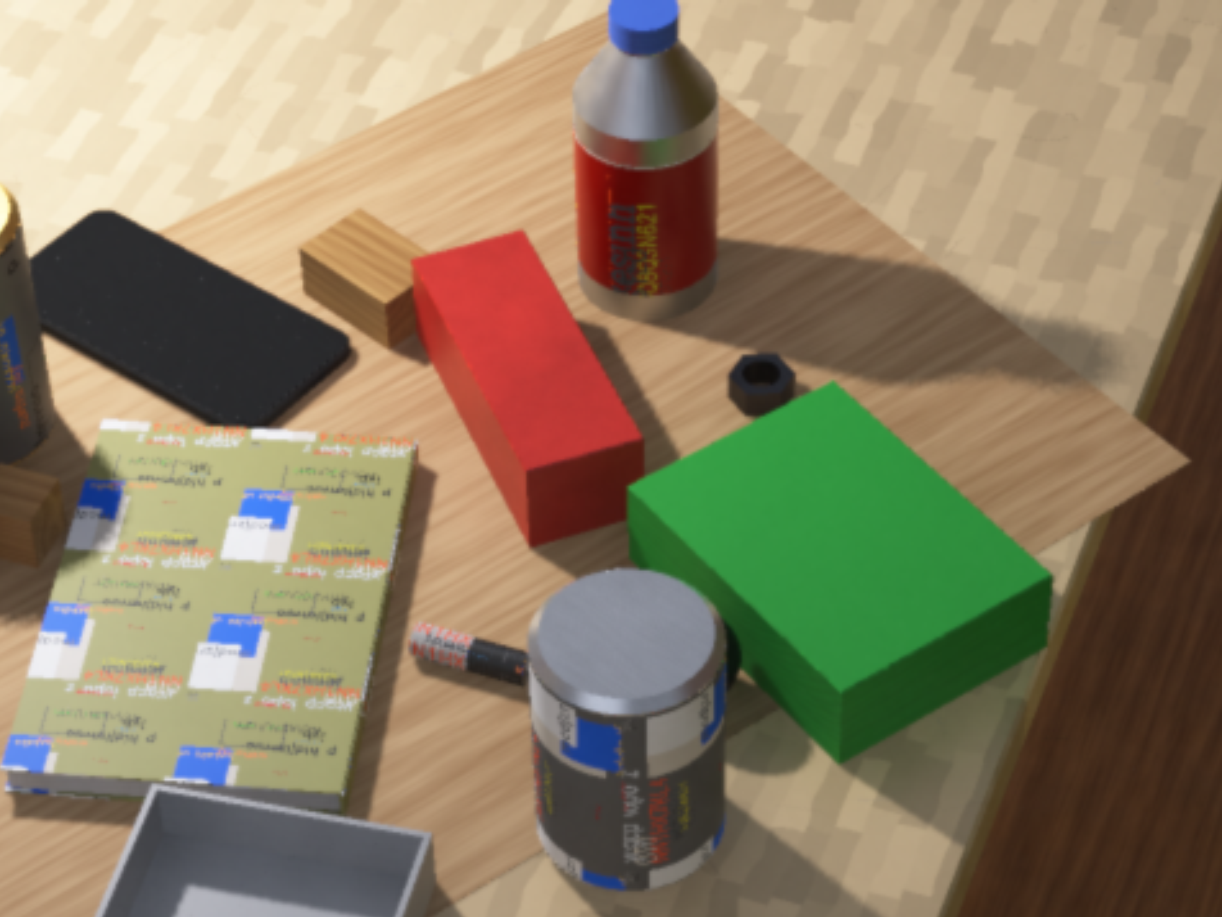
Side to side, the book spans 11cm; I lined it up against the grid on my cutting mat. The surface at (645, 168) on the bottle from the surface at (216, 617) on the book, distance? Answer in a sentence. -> I get 21cm.
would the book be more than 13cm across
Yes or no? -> No.
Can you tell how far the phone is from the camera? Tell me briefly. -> 127cm from the camera.
